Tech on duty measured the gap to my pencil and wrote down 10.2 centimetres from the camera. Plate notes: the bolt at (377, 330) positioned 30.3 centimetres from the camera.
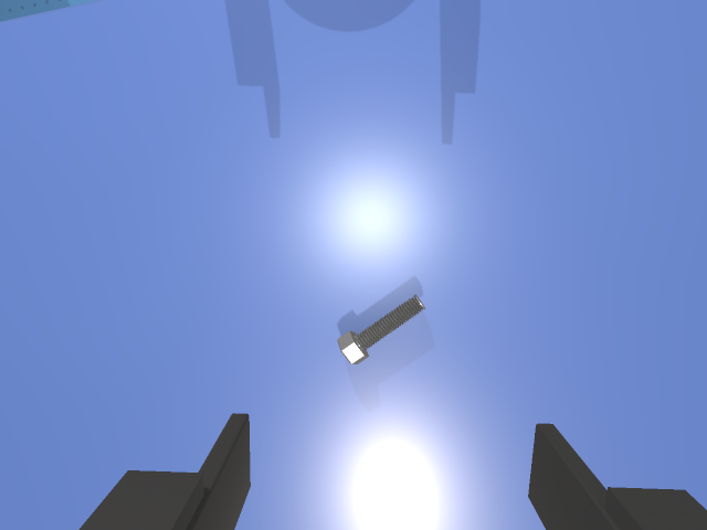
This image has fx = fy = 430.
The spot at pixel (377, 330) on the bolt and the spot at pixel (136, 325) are 18.1 centimetres apart.
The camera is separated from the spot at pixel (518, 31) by 28 centimetres.
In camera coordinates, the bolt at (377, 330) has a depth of 30.3 centimetres.
